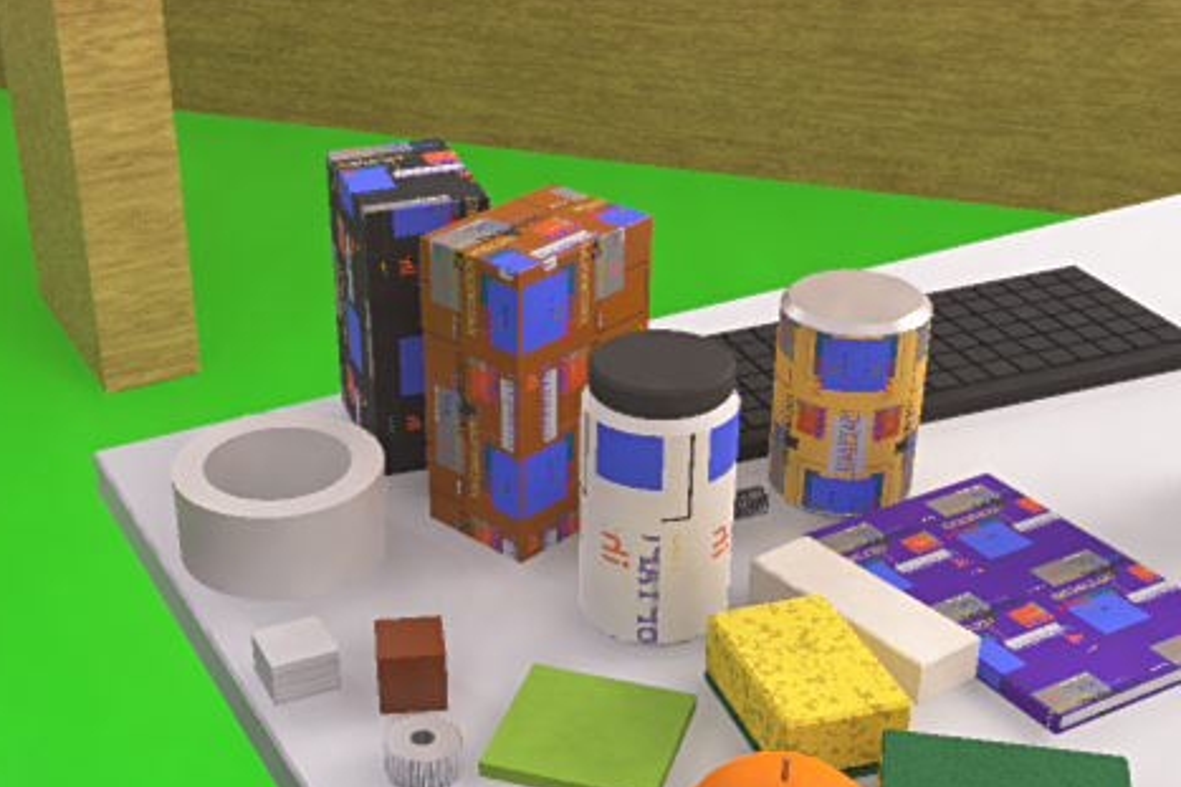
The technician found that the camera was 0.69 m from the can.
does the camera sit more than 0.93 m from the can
No
